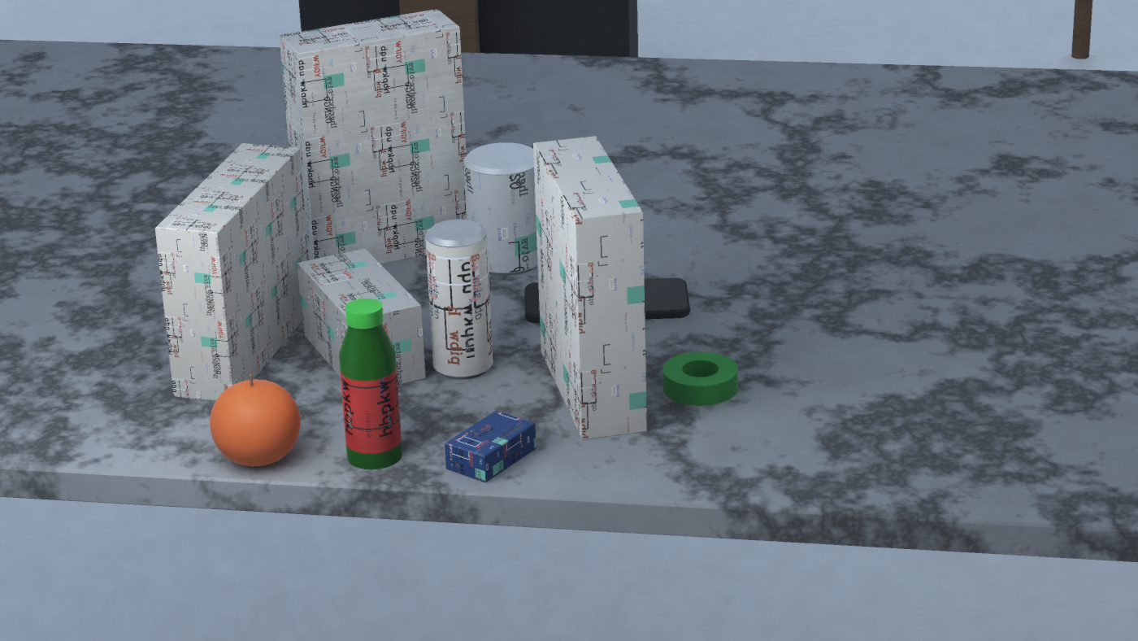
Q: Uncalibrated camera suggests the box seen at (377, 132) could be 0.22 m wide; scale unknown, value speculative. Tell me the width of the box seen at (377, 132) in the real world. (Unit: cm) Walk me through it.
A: Distance from the camera ≈ 238.6 cm
Opposite edges: (288, 146), (464, 131)
Apparent size = √((464 − 288)² + (146 − 131)²) = 177 px
Focal length ≈ 2500 px
Real size = distance from the camera × apparent size / focal length = 238.6 × 177 / 2500 = 16.9 cm
